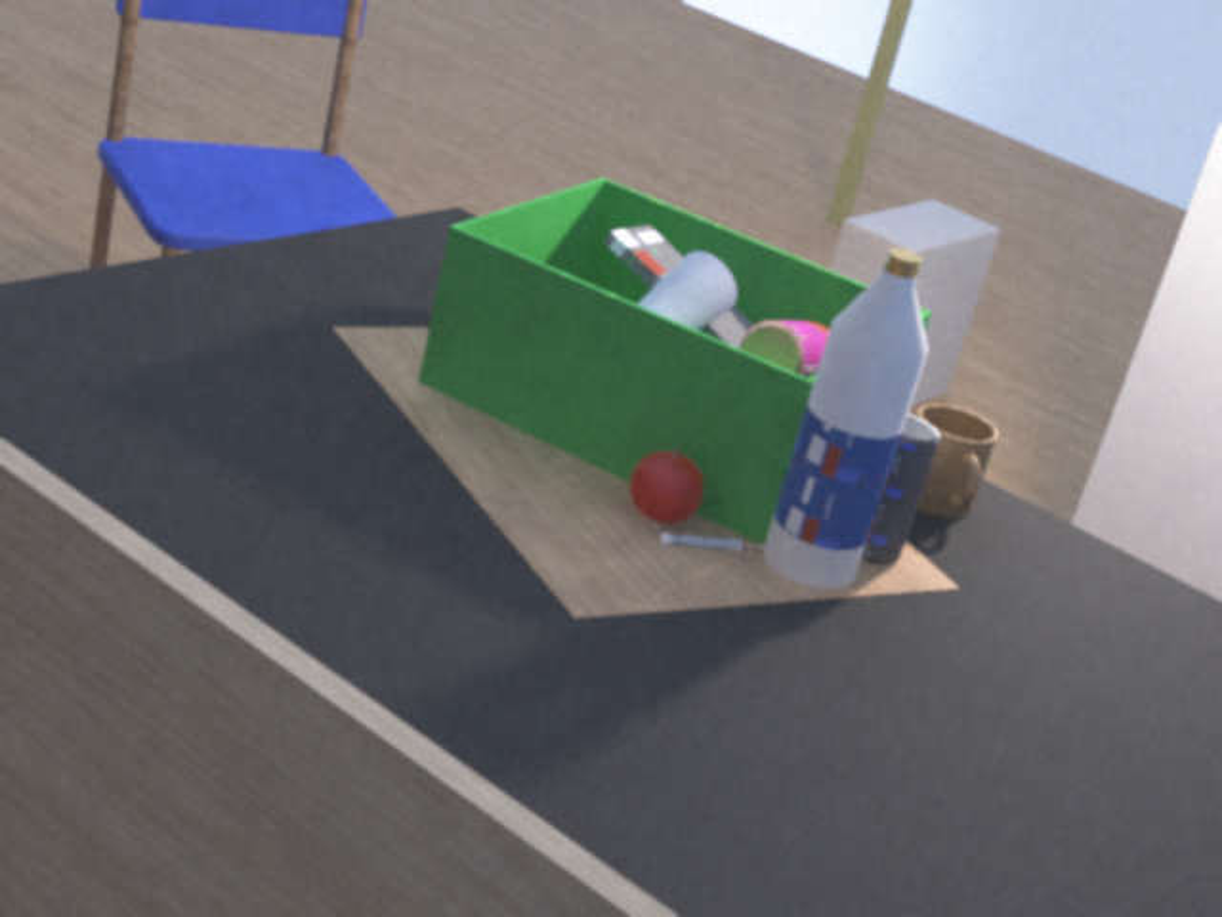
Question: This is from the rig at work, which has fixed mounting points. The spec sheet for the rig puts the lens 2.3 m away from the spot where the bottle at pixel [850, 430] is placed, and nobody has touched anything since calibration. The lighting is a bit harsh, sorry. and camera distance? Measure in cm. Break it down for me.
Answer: Depth ≈ 230.0 cm (given)
There's nothing to calculate: the depth is 230.0 cm.
